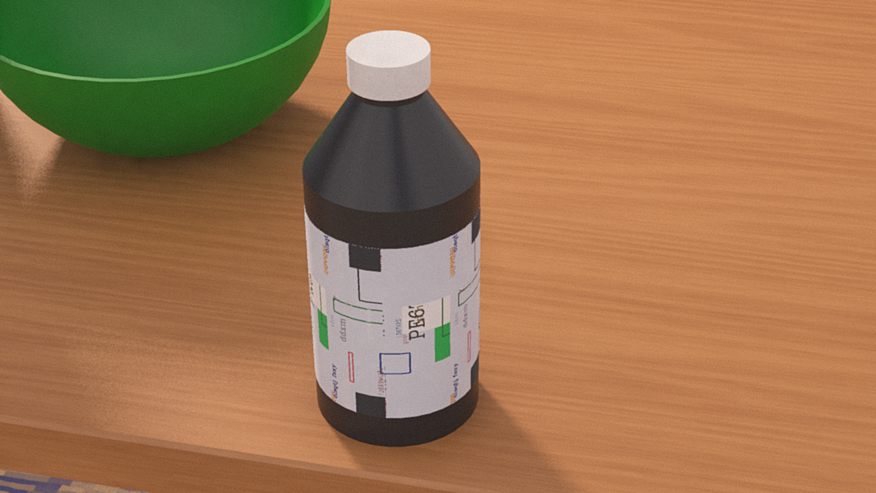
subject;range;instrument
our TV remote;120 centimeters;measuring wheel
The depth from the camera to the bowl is 86 centimeters.
